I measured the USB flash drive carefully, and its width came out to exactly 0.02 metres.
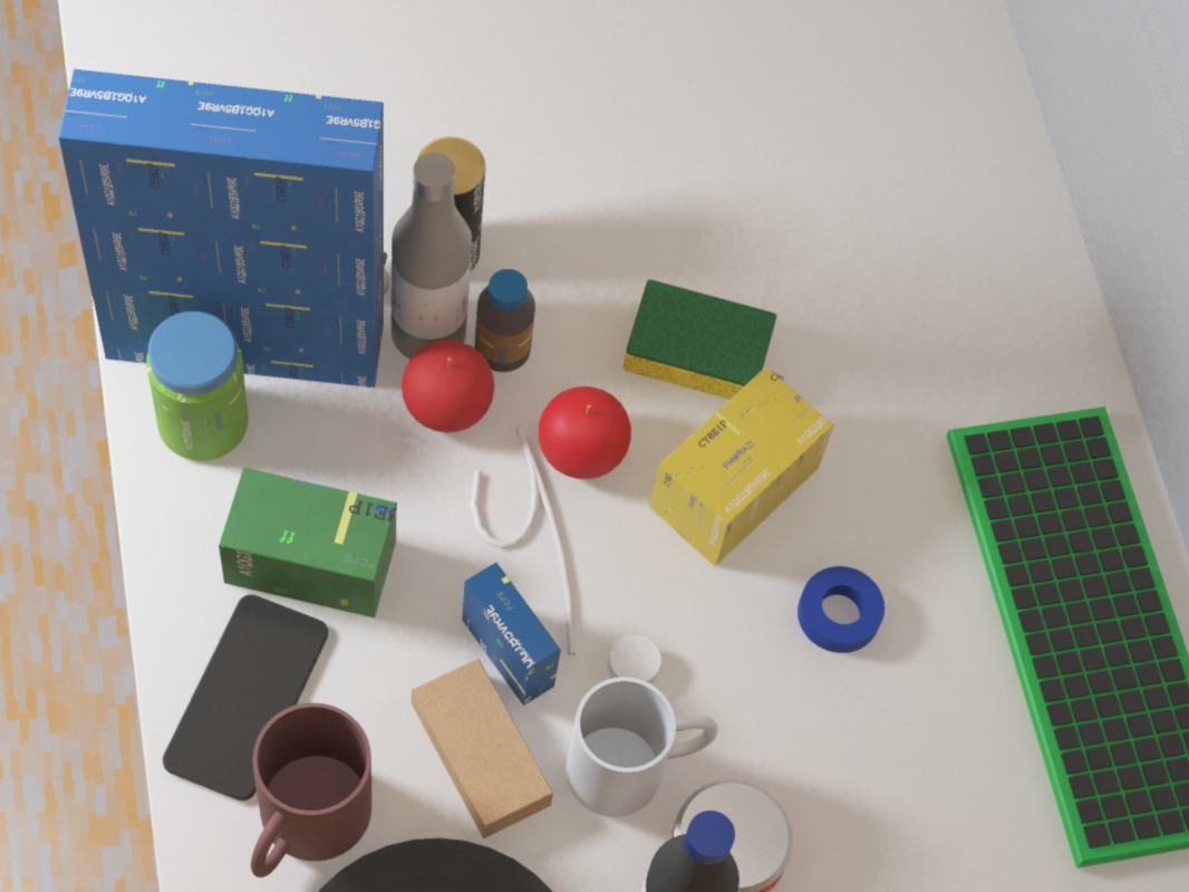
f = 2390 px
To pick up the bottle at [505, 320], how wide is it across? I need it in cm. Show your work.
Depth ≈ 183.6 cm
Opposite edges: (477, 318), (533, 322)
Apparent size = √((533 - 477)² + (322 - 318)²) = 56 px
Real size = depth · apparent size / focal length = 183.6 · 56 / 2390 = 4.3 cm
